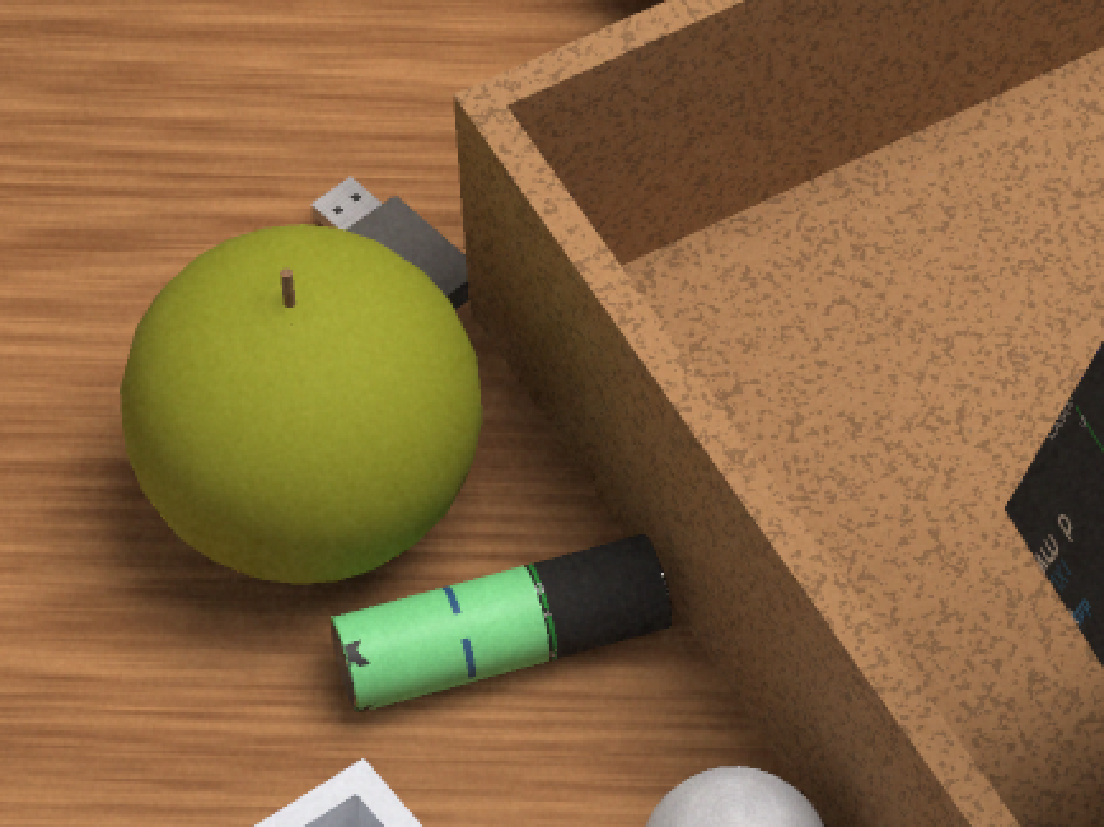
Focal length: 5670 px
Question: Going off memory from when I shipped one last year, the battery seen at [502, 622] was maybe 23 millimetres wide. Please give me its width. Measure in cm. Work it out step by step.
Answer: Depth ≈ 119.9 cm
Endpoints: (489, 577), (514, 668)
Size in the image = sqrt((514 - 489)^2 + (668 - 577)^2) = 94 px
Actual size = depth * size in the image / focal length = 119.9 * 94 / 5670 = 2.0 cm
